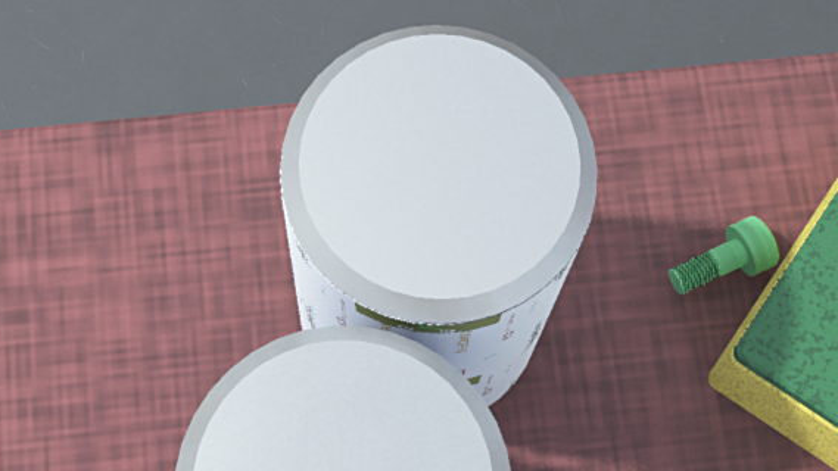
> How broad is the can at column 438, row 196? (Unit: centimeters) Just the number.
6.5
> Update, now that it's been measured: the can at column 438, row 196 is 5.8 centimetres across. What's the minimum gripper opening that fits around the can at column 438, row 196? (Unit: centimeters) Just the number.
5.8
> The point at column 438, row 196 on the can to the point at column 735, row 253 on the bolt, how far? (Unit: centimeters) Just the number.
12.7
